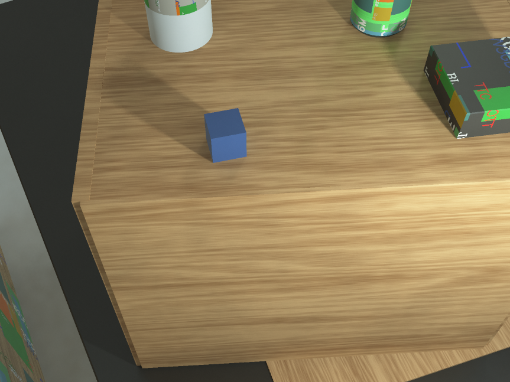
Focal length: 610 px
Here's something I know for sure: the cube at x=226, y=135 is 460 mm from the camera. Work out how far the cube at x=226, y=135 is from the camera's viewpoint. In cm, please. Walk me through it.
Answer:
Distance: about 46.0 cm (given)
So the depth is 46.0 cm.
